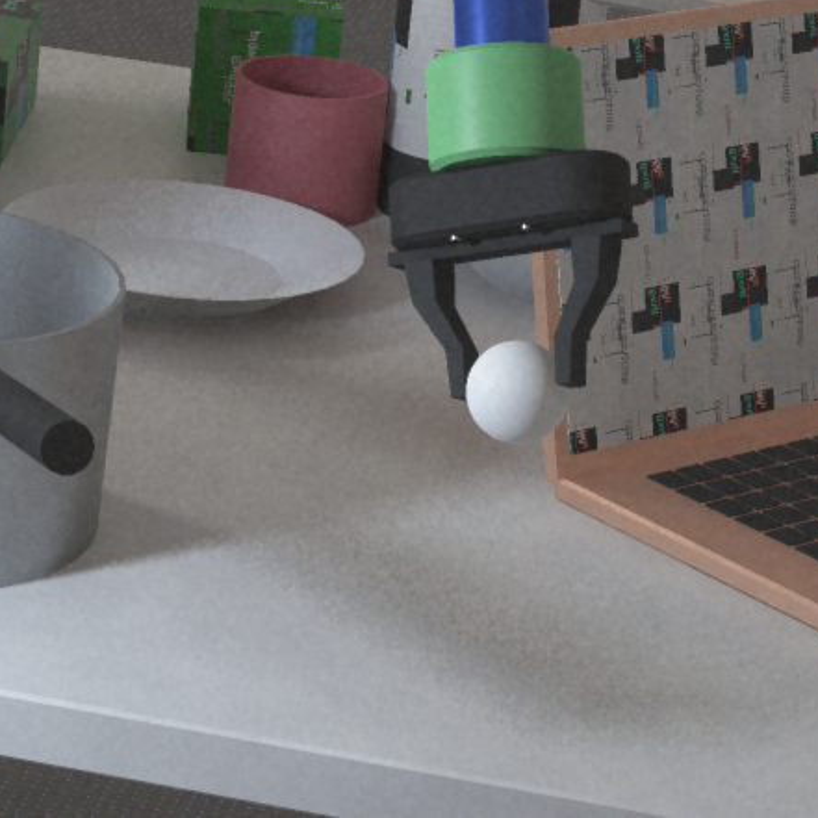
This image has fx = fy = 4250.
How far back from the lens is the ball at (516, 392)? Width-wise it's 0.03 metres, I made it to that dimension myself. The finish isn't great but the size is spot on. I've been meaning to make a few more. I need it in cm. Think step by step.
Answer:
True span ≈ 3.0 cm (from the question)
Edge pixels: (471, 413), (555, 375)
Span in the image = sqrt((555 - 471)^2 + (413 - 375)^2) = 92 px
Depth = focal length * true span / span in the image = 4250 * 3.0 / 92 = 138.6 cm
